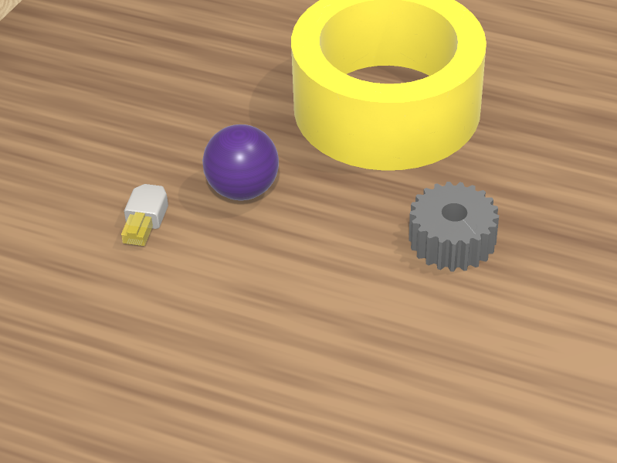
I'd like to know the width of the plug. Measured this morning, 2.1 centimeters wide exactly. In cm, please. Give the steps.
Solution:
Real size ~ 2.1 cm (as stated)
No estimate is needed, so the answer is 2.1 cm.
